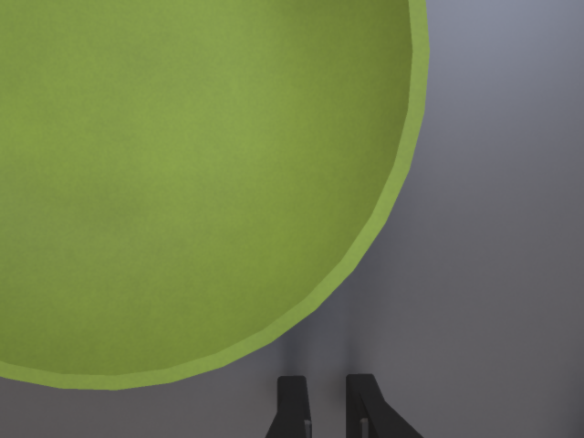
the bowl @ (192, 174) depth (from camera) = 11.1 centimetres.
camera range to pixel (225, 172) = 11.1 centimetres.
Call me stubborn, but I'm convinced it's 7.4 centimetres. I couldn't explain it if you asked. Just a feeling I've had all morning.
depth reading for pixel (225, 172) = 11.1 centimetres.
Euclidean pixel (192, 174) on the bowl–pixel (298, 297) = 3.8 centimetres.
